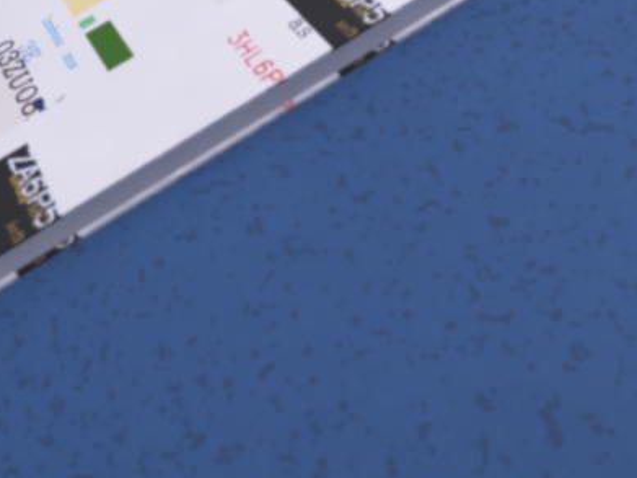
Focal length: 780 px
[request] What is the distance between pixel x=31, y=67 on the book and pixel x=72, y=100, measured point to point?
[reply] Looks like 20 mm.
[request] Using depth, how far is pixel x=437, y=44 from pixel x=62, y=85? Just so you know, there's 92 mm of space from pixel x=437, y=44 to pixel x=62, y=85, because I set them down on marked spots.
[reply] It comes to 92 mm.
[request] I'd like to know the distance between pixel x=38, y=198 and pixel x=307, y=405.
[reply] 76 mm
